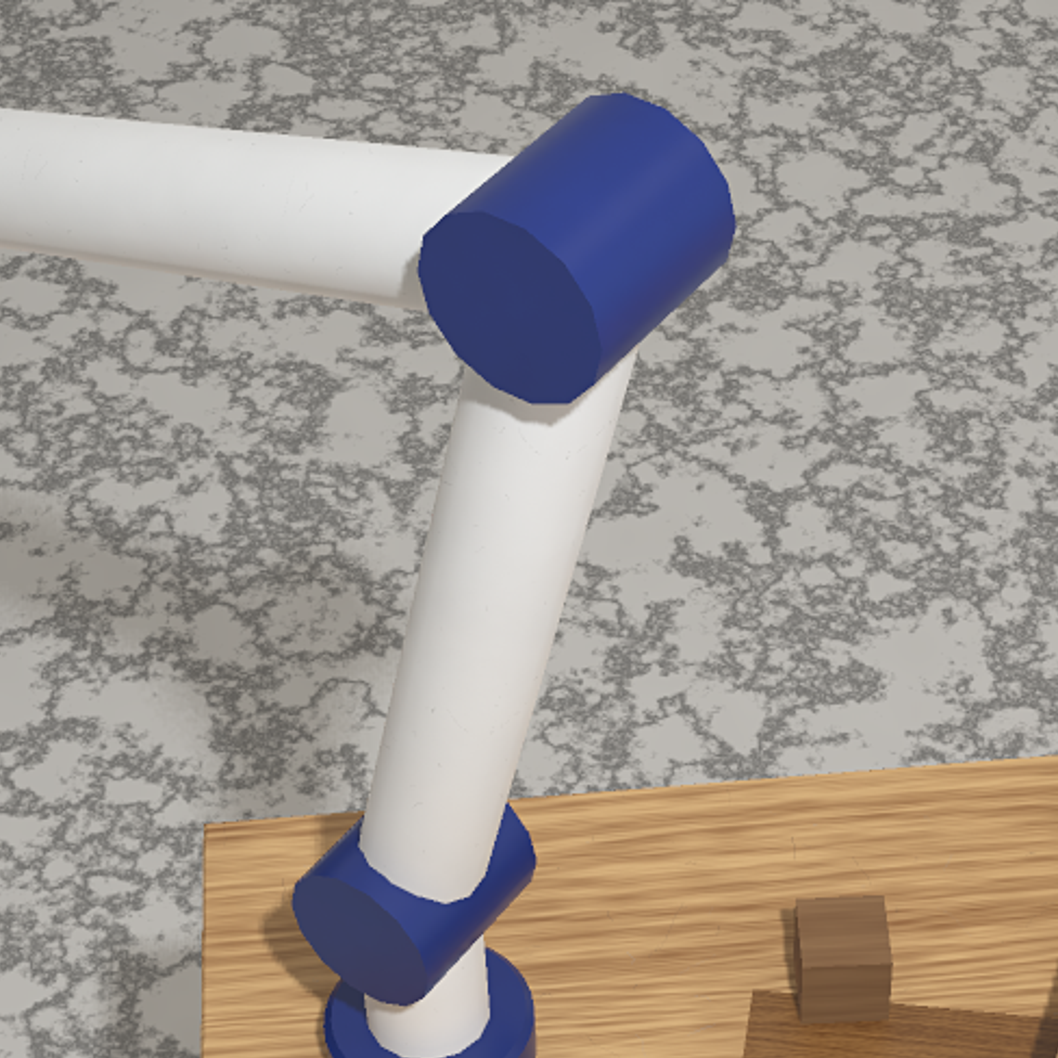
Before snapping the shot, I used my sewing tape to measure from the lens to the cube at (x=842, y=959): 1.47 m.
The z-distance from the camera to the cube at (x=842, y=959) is 1.47 m.
